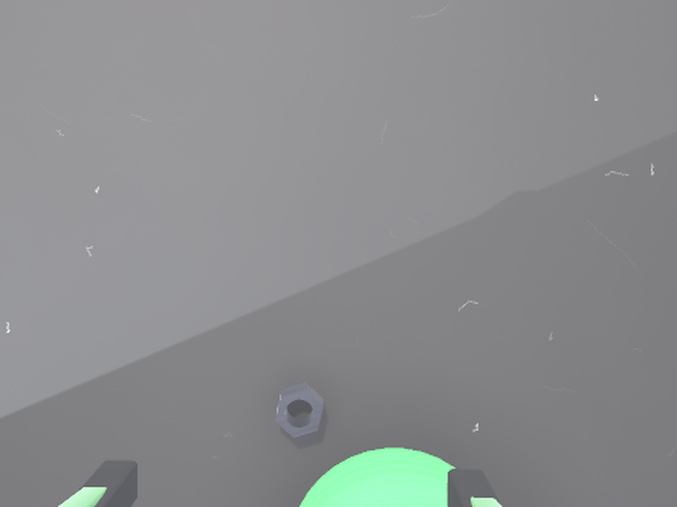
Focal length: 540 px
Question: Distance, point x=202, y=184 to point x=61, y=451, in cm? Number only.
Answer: 11.5

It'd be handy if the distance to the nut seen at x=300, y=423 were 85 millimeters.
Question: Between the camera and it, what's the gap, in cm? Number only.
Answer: 20.6

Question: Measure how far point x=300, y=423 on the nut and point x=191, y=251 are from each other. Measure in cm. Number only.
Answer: 7.6

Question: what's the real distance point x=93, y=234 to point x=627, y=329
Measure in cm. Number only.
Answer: 20.6

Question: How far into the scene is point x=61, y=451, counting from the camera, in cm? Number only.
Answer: 20.8

